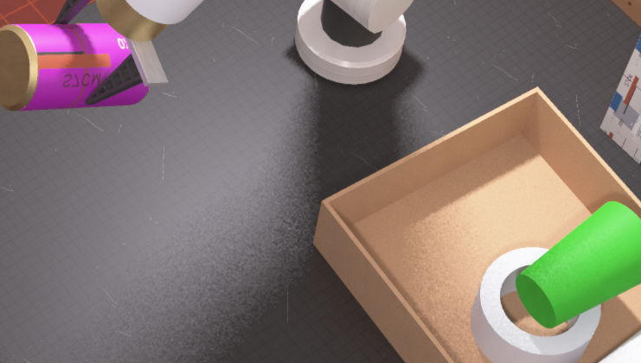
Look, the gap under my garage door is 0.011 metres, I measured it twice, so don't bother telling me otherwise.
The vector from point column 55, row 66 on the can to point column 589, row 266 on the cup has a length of 0.51 metres.
